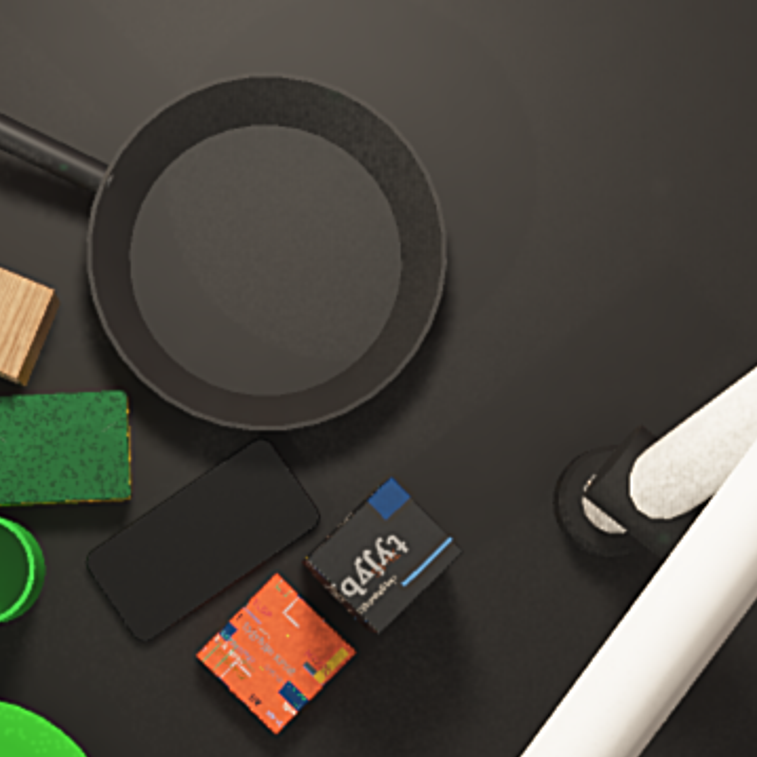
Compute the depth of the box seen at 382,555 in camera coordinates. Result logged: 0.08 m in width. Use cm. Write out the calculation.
Real size ~ 8.0 cm (from the question)
Edge pixels: (338, 600), (426, 512)
Size in the image = sqrt((426 - 338)**2 + (600 - 512)**2) = 124 px
Focal length ~ 2230 px
Depth = focal length * real size / size in the image = 2230 * 8.0 / 124 = 143.9 cm
